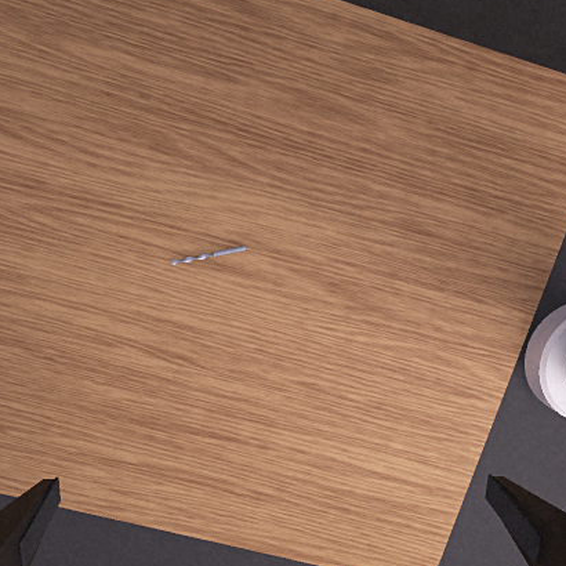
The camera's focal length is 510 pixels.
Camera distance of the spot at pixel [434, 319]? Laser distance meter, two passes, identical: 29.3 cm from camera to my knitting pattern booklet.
38.4 cm.
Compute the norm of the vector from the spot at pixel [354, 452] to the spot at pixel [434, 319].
11.8 cm.
